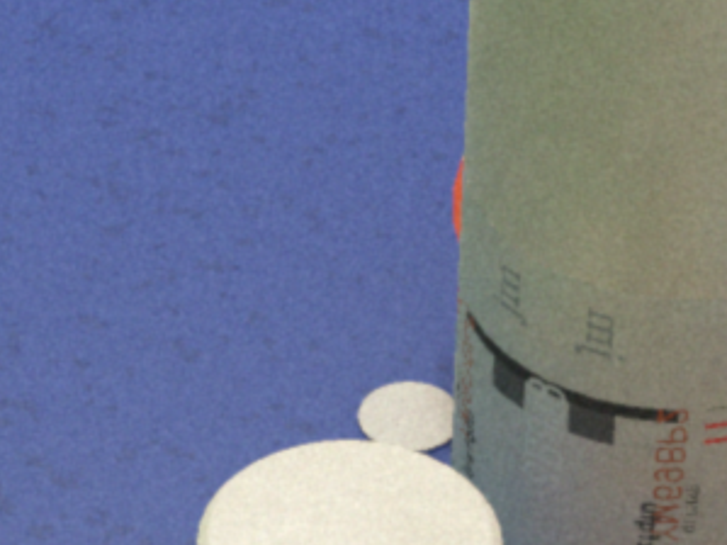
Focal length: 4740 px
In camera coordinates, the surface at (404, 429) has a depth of 1148 millimetres.
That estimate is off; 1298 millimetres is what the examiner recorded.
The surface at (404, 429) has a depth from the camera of 1298 millimetres.
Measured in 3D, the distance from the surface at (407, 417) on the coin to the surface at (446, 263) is 70 millimetres.
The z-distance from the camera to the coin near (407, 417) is 1302 millimetres.
